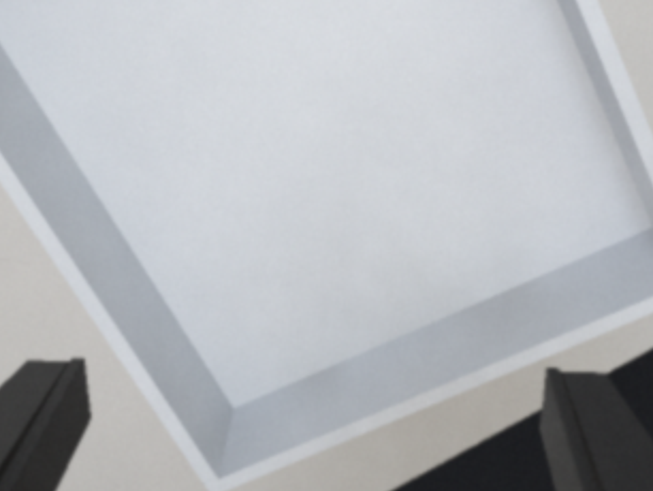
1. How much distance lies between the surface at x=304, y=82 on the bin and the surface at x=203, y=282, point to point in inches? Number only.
4.8
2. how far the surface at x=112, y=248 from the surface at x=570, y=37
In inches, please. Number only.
9.7
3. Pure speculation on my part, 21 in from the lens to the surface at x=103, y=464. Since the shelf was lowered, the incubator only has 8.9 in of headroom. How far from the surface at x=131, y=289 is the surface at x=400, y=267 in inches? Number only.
5.4
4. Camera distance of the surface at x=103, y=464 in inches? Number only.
20.9
